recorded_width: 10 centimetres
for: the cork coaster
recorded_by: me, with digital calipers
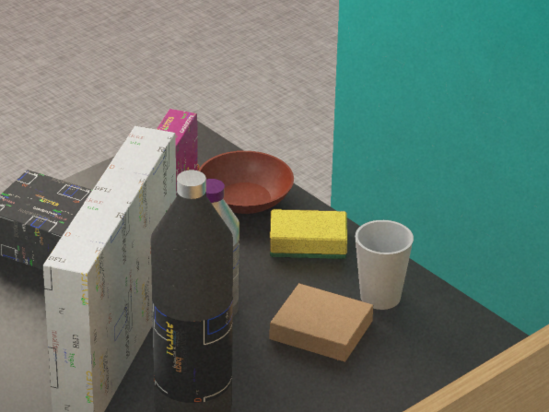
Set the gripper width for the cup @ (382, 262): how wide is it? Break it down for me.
Distance from the camera ≈ 232.1 cm
Opposite edges: (357, 264), (407, 264)
Apparent size = 407 - 357 = 50 px
Focal length ≈ 1950 px
Real size = distance from the camera * apparent size / focal length = 232.1 * 50 / 1950 = 6.0 cm
